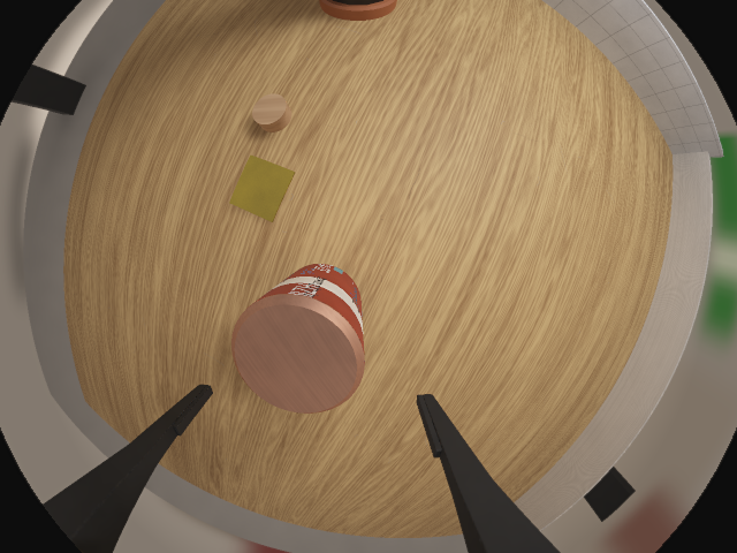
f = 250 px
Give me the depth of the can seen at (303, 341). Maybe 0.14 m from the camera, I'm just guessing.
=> Approx. 0.114 m
